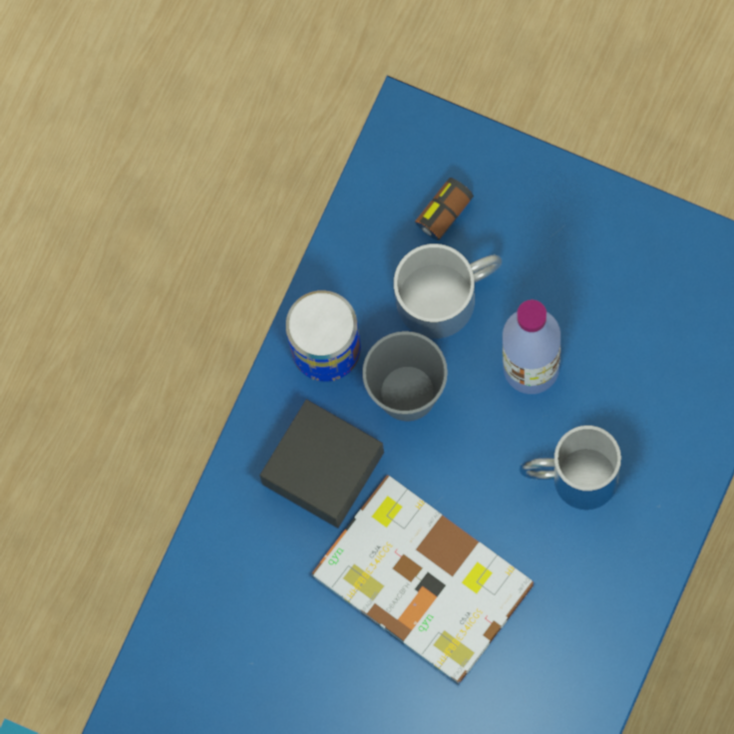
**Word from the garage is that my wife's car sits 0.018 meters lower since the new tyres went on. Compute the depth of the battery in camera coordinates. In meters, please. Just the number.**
4.3

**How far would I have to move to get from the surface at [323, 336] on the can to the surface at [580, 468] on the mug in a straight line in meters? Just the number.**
0.3

